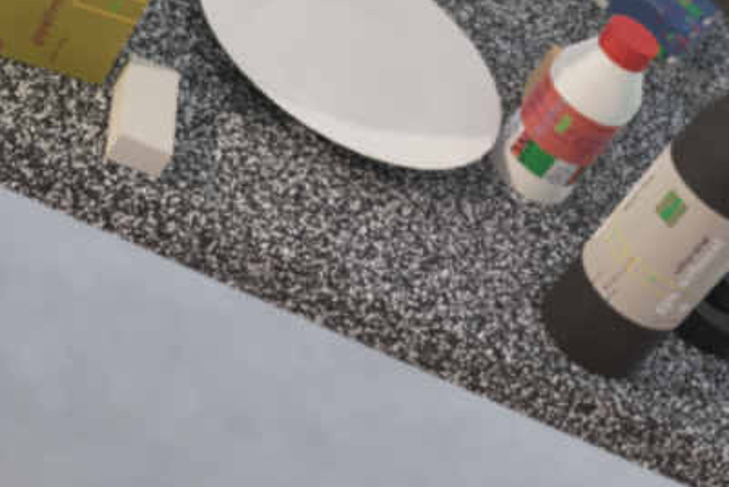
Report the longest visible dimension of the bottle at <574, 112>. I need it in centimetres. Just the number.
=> 11.2
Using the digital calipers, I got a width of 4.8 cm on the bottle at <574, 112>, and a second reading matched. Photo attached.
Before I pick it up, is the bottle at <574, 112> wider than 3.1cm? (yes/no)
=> yes
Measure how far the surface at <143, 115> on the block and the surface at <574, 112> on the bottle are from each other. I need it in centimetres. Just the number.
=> 24.1
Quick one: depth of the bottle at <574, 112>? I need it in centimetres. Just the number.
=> 94.1
